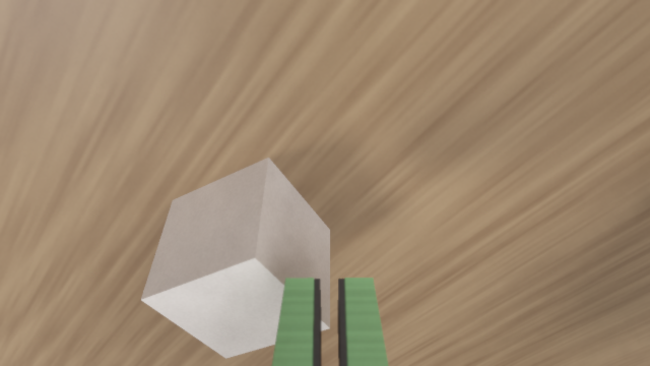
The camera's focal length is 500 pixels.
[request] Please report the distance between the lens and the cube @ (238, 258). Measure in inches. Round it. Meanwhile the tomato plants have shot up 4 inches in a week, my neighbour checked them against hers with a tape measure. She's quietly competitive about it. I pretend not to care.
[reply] 5 inches.
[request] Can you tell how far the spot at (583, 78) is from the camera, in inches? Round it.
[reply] 6 inches.
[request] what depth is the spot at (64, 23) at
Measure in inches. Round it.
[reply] 5 inches.
